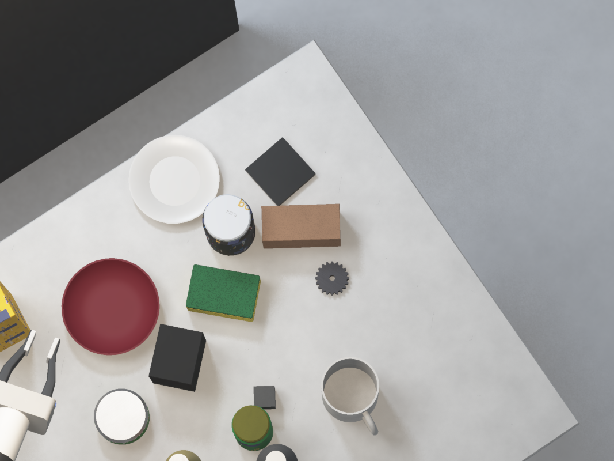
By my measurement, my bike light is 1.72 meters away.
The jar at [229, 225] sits 3.35 meters from the camera.
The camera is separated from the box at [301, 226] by 3.4 meters.
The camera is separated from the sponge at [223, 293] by 3.4 meters.
